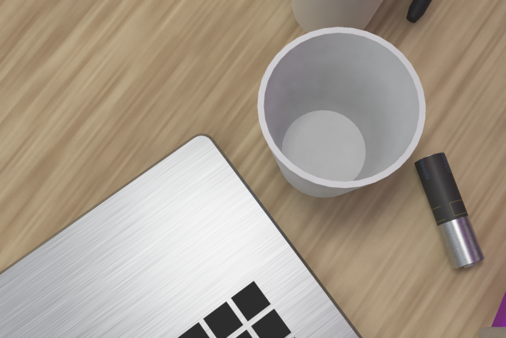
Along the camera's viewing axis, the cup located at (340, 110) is 0.413 m out.
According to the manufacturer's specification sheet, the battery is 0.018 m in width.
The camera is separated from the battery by 0.4 m.
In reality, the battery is 0.018 m wide.
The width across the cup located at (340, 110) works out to 0.081 m.
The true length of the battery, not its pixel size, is 0.067 m.
